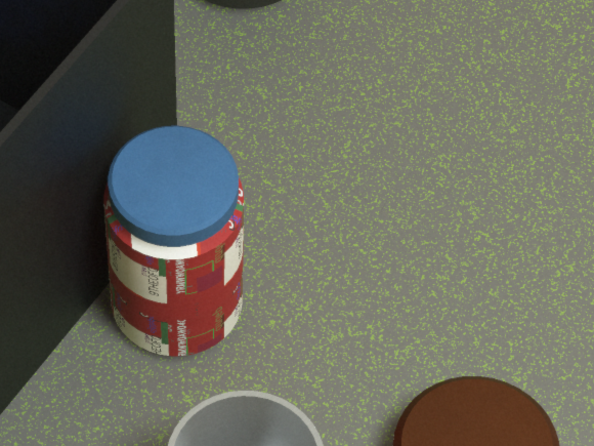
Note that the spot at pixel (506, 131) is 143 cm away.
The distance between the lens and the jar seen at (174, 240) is 125 cm.
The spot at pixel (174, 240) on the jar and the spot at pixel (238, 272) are 7 cm apart.
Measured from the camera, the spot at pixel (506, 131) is 143 cm away.
